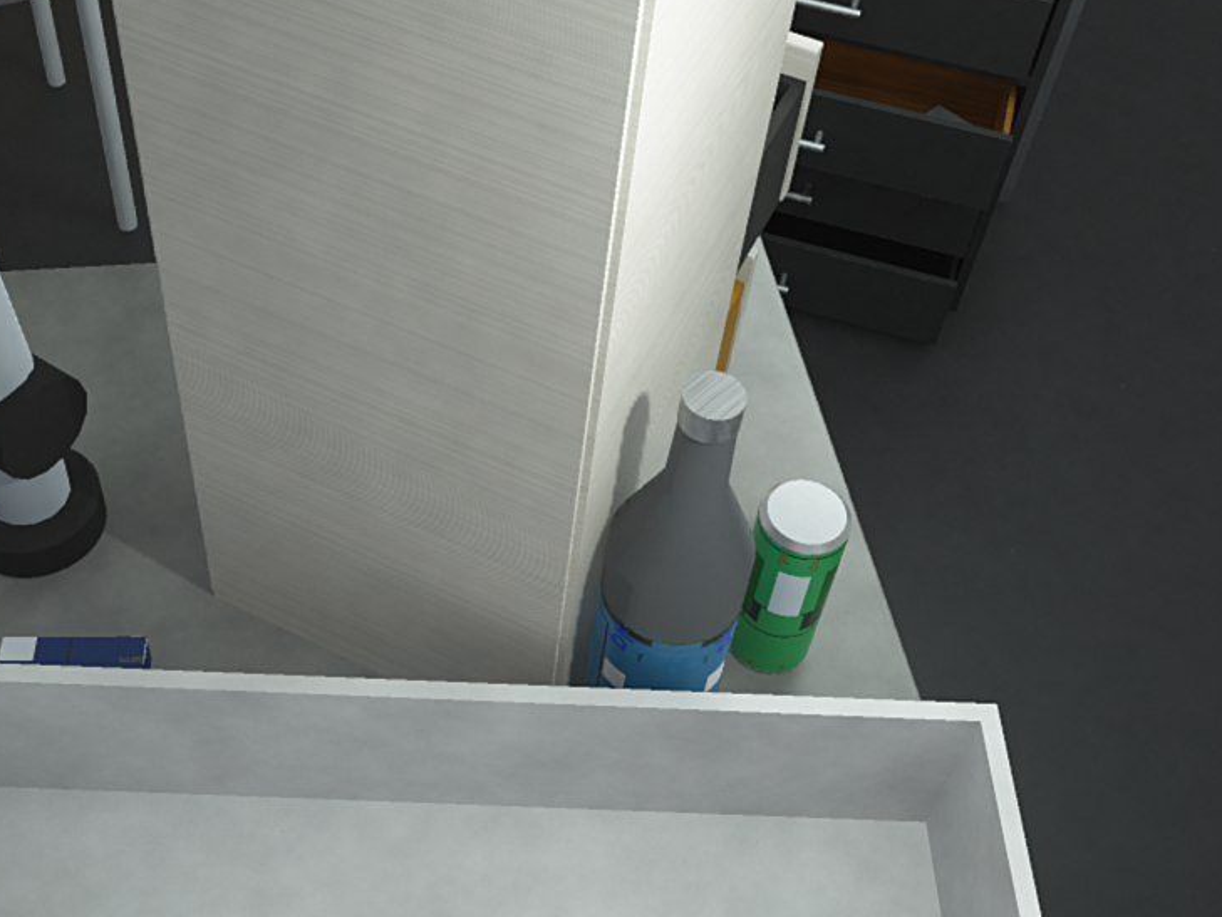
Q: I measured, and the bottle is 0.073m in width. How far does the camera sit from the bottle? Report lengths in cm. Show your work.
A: Actual size ≈ 7.3 cm (given)
Endpoints: (610, 522), (754, 546)
Size in the image = √((754 - 610)² + (546 - 522)²) = 146 px
Focal length ≈ 1550 px
Distance from the camera = focal length × actual size / size in the image = 1550 × 7.3 / 146 = 77.5 cm
